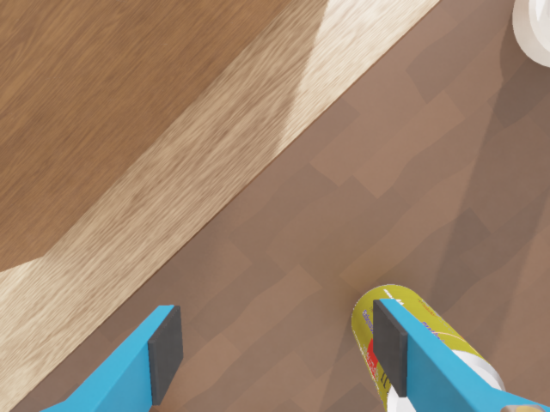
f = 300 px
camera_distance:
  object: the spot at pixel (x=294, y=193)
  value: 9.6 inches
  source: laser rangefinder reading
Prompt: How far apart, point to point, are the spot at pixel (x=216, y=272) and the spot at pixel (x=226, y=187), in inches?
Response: 23.2 inches

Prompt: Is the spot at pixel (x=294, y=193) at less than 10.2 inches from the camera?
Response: yes

